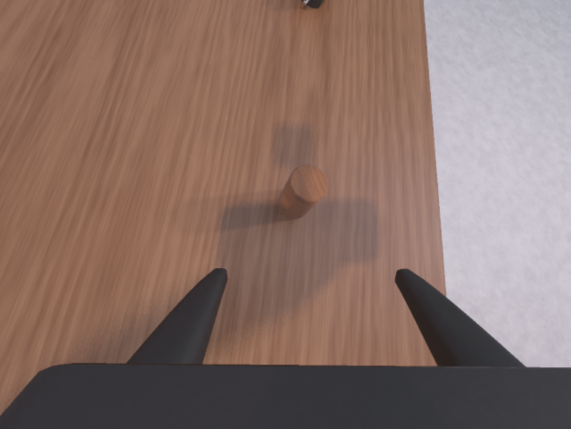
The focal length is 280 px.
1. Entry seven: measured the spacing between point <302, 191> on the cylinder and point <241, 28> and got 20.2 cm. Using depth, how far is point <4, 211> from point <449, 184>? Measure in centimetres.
133.3
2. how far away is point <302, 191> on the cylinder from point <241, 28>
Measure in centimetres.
20.2
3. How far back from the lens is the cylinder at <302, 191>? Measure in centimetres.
18.9
